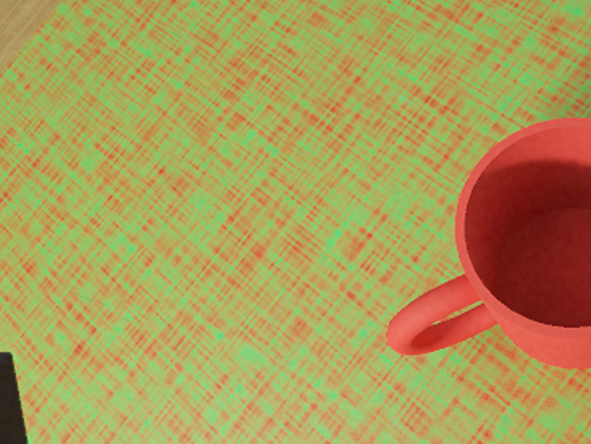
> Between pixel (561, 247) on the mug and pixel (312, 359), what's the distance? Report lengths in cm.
~12 cm
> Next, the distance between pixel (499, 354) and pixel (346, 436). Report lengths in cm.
~7 cm
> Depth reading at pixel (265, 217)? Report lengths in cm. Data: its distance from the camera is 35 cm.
35 cm
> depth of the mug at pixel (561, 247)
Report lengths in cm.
~29 cm
